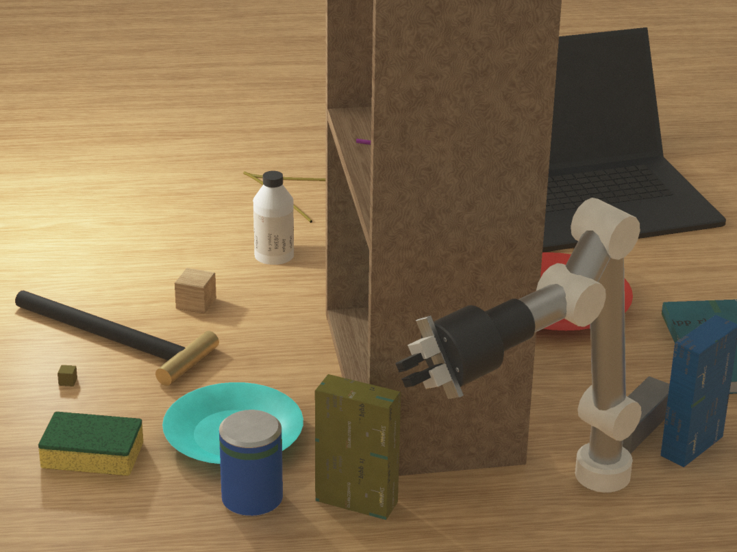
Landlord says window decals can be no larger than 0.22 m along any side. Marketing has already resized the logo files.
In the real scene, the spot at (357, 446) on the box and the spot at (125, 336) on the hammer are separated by 0.5 m, point to point.
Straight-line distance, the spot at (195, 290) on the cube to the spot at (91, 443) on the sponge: 0.4 m.
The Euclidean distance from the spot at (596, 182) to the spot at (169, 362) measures 0.9 m.
